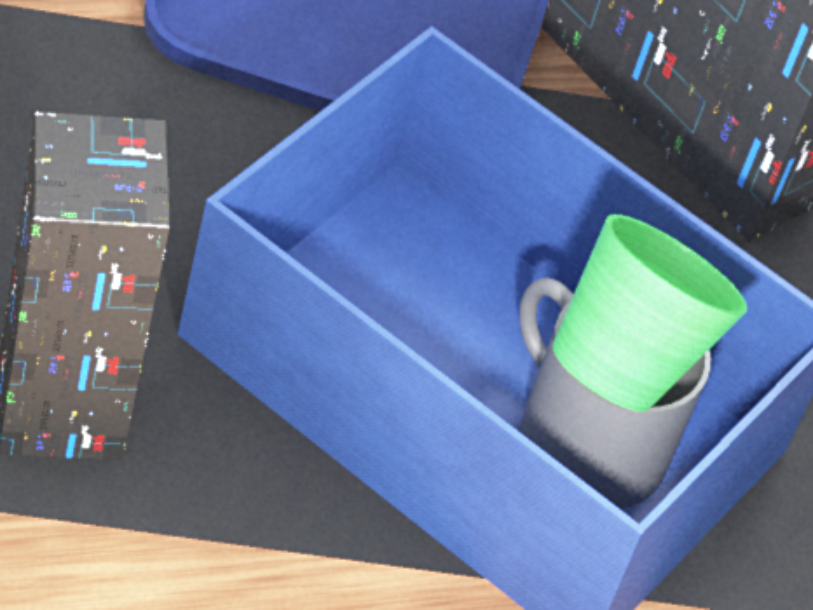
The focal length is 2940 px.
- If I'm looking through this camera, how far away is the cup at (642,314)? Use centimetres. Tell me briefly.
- 154cm or so.
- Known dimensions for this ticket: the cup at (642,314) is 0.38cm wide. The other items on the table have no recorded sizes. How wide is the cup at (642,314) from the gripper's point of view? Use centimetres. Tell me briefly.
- About 7cm, going by the photo. Is 0.38cm a typo?
